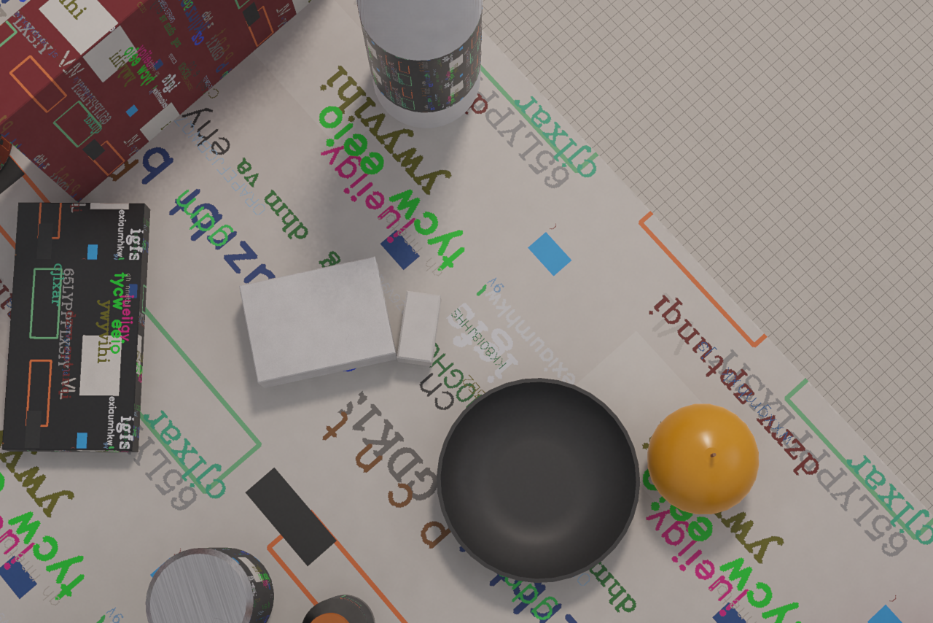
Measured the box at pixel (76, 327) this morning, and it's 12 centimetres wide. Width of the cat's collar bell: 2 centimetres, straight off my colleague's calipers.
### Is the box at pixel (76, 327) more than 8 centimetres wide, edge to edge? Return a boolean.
true

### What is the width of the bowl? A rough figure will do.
18 centimetres wide.

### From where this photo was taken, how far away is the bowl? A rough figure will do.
That's 121 centimetres.

